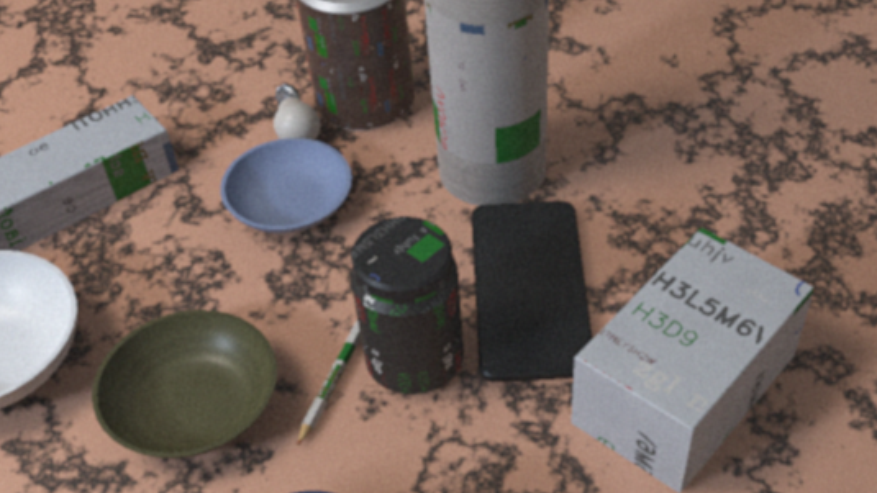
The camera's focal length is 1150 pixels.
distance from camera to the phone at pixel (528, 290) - 29 inches
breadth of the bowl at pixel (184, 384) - 4 inches
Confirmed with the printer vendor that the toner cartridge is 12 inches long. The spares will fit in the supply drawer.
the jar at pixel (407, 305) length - 4 inches
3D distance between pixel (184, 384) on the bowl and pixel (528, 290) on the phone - 9 inches
